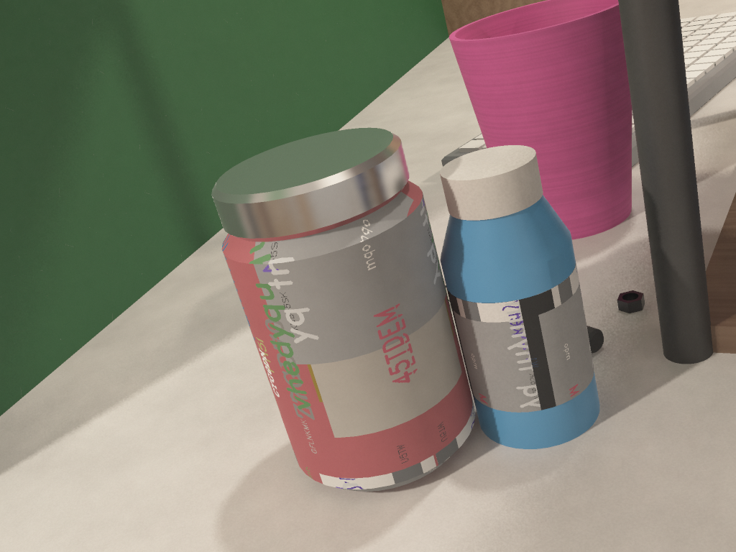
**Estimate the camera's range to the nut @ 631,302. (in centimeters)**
That's 33 cm.

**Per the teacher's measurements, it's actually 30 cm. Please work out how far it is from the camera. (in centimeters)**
You said it's 30 cm.

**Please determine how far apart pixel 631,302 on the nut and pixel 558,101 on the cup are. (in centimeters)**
It comes to 9.4 cm.

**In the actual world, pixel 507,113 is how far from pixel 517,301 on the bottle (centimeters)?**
It comes to 15.1 cm.

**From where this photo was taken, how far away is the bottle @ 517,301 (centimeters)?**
That's 22.4 cm.

